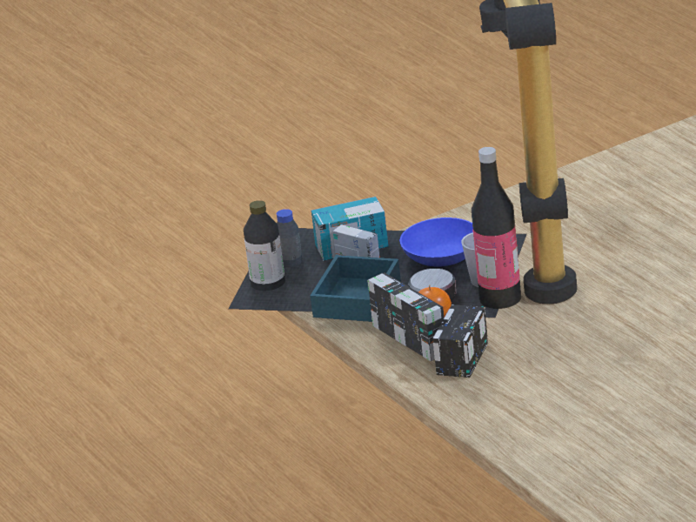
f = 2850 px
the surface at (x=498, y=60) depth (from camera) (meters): 7.4
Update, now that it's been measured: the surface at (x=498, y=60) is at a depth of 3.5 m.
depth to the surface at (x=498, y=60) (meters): 3.5
